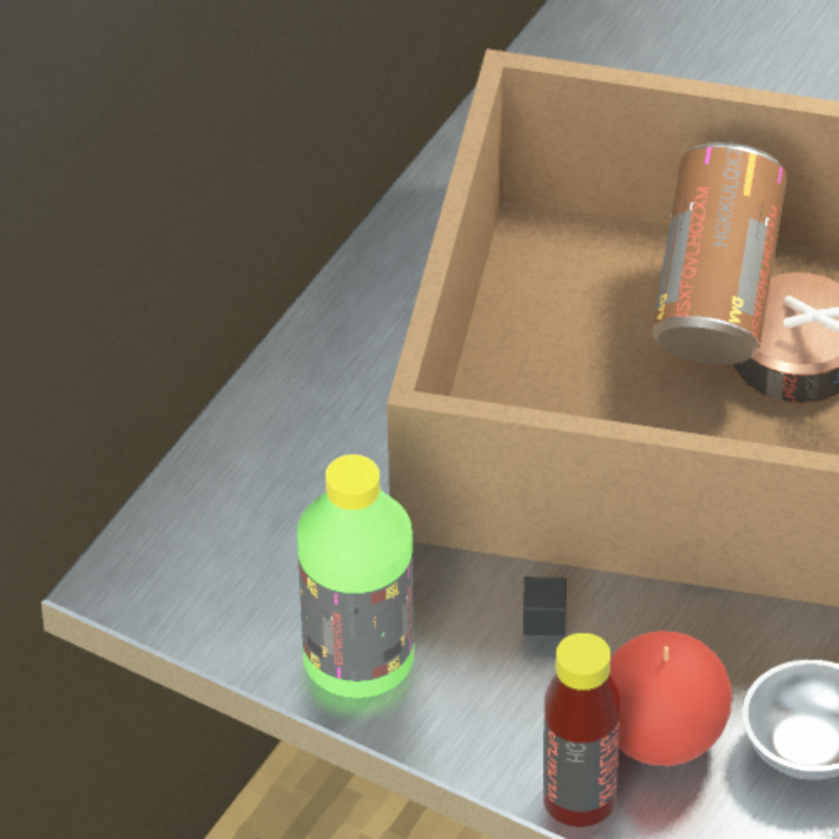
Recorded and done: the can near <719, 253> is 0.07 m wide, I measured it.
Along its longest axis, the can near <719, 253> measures 0.14 m.
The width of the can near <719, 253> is 0.07 m.
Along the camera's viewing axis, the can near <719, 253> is 3.16 m out.
